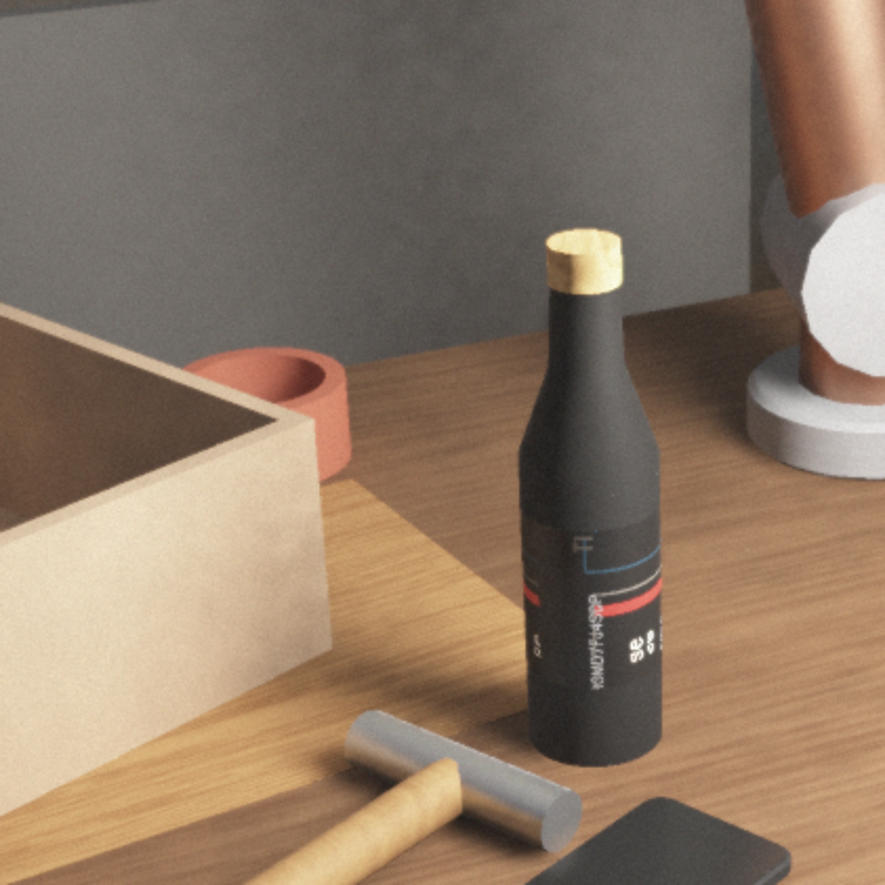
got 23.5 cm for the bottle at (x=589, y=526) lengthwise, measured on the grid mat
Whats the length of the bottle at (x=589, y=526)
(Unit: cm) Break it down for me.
Real size = 23.5 cm (your figure)
No estimate is needed, so the answer is 23.5 cm.
